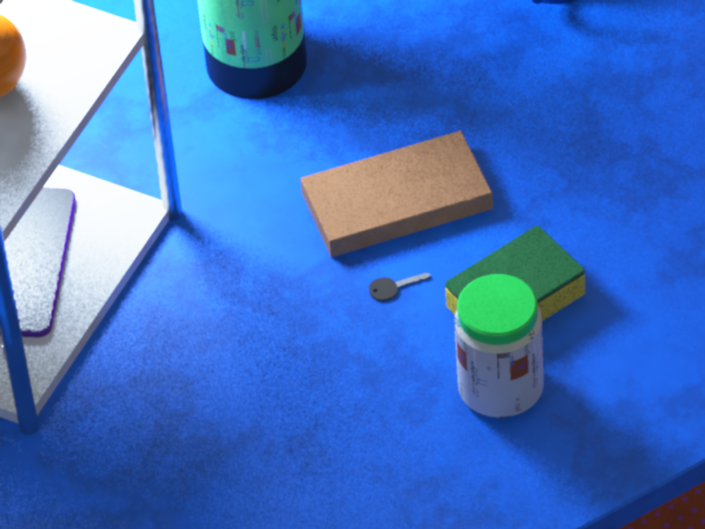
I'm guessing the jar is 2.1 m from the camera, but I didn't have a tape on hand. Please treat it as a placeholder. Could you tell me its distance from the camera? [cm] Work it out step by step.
True size ≈ 11.9 cm
Opposite edges: (496, 274), (501, 416)
Size in pixels = sqrt((501 - 496)^2 + (416 - 274)^2) = 142 px
Focal length ≈ 4040 px
Distance = focal length * true size / size in pixels = 4040 * 11.9 / 142 = 338.6 cm
